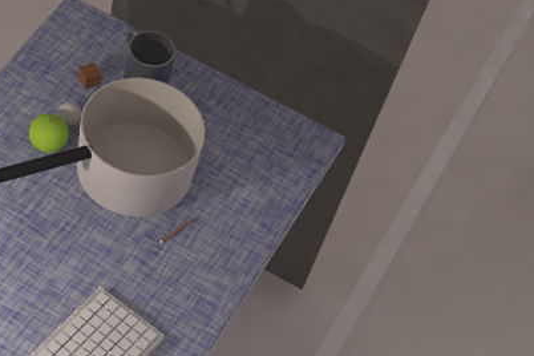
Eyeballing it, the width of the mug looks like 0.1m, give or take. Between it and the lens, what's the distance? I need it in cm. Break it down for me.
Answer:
True size ~ 7.8 cm
Opposite edges: (128, 53), (173, 58)
Size in the image = sqrt((173 - 128)**2 + (58 - 53)**2) = 45 px
Focal length ~ 1300 px
Distance = focal length * true size / size in the image = 1300 * 7.8 / 45 = 225.3 cm
